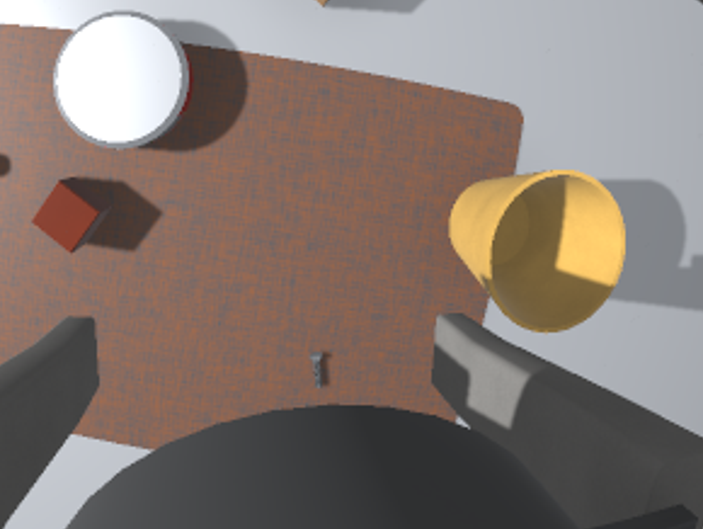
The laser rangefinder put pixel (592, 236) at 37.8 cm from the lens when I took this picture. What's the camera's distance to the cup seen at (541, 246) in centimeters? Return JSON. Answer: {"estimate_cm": 43.3}
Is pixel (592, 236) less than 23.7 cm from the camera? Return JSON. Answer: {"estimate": false}
